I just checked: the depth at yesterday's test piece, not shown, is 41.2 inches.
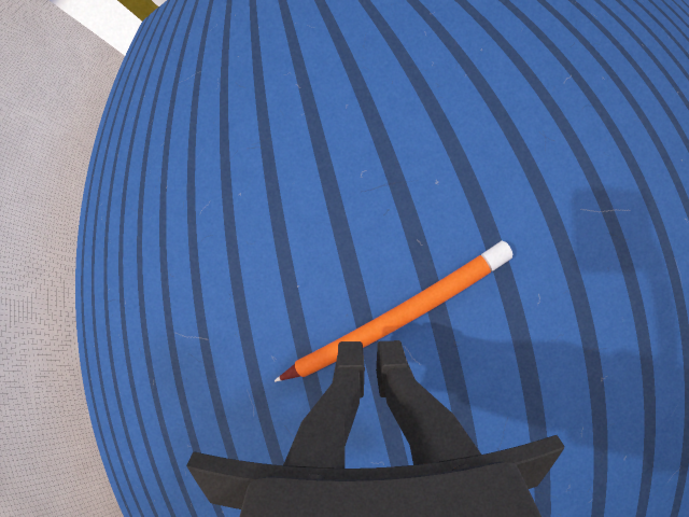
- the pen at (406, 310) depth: 5.4 inches.
